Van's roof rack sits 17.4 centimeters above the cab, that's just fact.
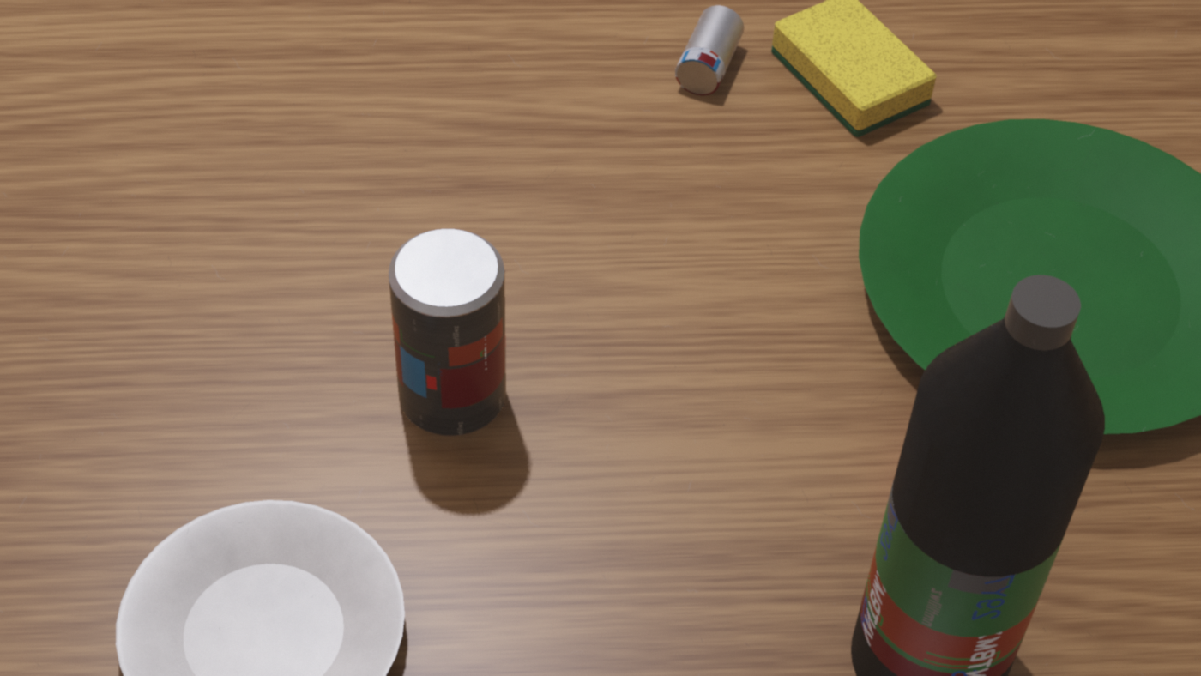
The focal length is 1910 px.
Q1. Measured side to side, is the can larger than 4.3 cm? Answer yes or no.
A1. Yes

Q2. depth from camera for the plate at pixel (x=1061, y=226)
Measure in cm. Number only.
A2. 128.2

